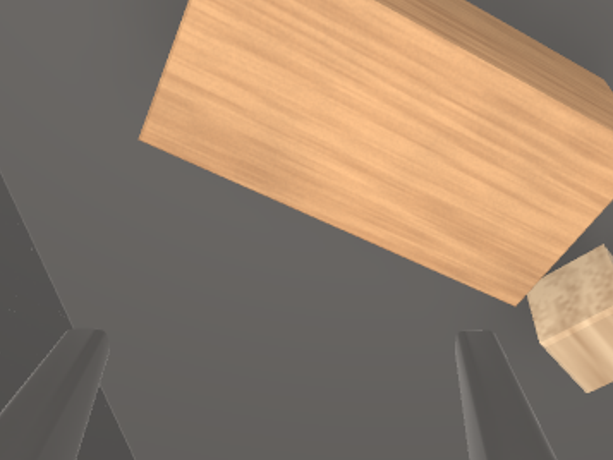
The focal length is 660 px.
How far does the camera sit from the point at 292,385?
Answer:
281 millimetres
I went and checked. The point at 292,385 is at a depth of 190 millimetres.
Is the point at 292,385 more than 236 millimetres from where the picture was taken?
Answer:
nope
